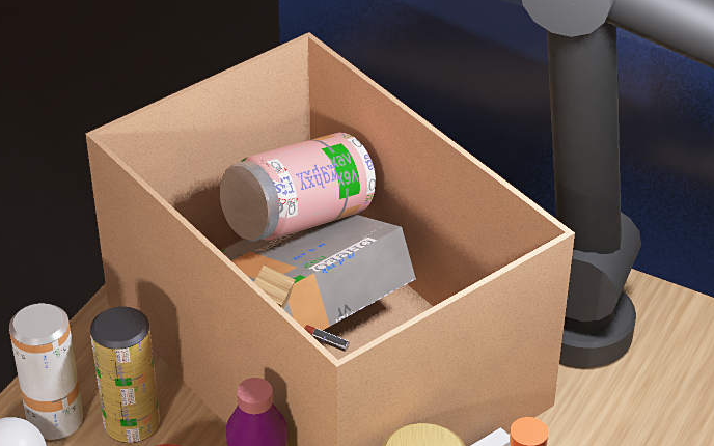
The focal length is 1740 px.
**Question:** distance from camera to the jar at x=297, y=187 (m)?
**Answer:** 1.63 metres

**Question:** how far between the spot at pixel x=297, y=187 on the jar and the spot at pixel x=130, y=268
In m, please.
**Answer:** 0.18 metres

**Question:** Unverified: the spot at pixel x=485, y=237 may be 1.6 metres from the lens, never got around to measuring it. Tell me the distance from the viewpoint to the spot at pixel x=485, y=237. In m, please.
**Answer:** 1.61 metres

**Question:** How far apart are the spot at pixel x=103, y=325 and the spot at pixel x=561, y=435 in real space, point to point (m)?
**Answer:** 0.44 metres

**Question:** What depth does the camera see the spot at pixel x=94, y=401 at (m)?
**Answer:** 1.65 metres

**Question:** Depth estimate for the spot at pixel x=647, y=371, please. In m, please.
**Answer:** 1.68 metres

